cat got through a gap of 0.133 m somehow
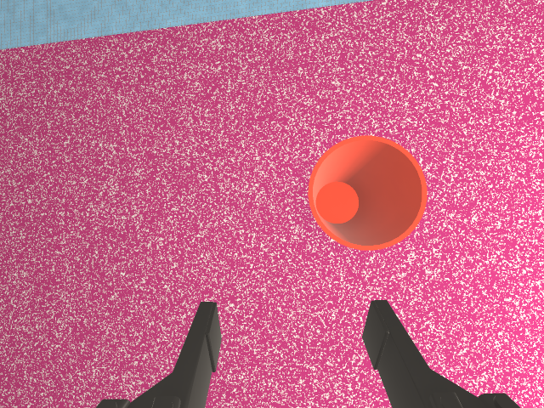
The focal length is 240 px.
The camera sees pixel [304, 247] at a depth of 0.272 m.
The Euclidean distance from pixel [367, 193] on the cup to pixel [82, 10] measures 1.781 m.
